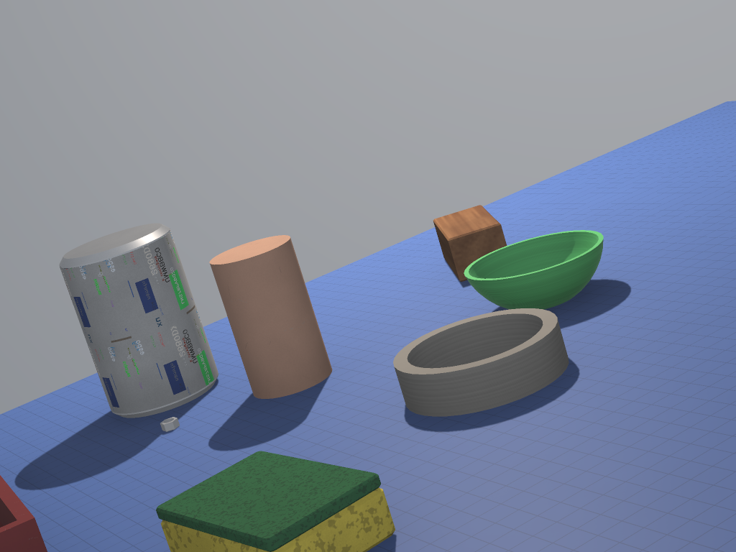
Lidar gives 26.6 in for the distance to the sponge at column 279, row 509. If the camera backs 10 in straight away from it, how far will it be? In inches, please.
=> 36.6
